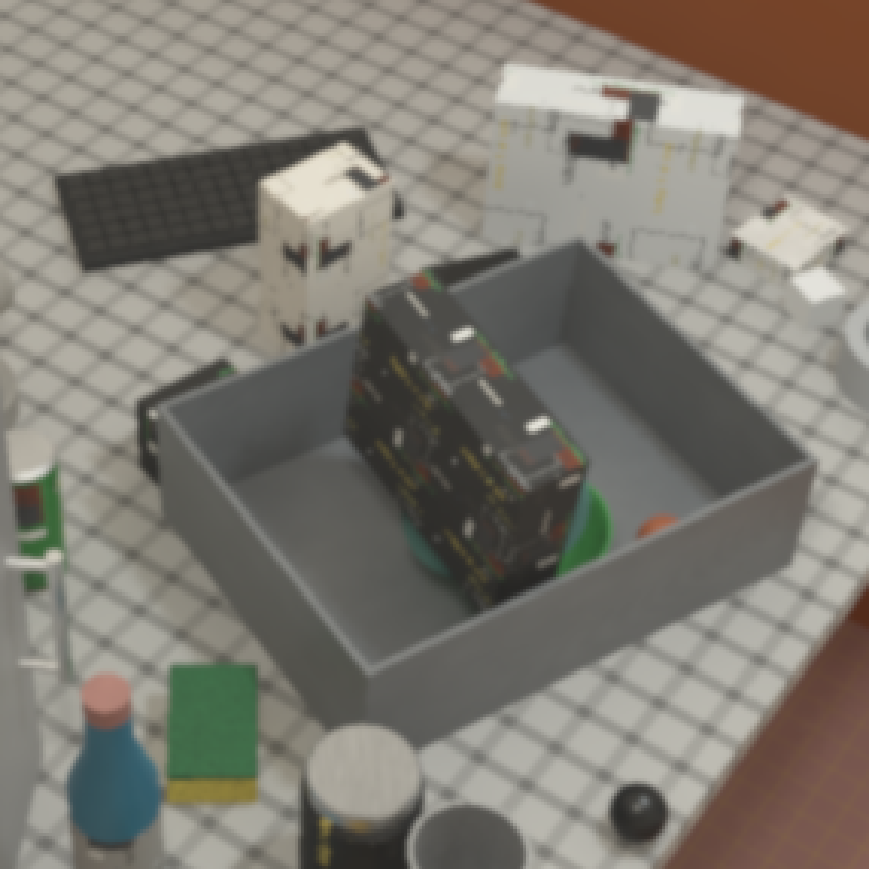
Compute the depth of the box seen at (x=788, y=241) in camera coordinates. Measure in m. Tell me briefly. It's about 1.94 m away.
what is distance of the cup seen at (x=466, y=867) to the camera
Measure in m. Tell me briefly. It's about 1.45 m away.
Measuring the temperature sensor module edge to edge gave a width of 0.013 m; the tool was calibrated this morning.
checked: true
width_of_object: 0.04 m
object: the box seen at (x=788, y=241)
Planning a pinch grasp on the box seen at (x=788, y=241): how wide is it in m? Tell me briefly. 0.04 m, as you mentioned.
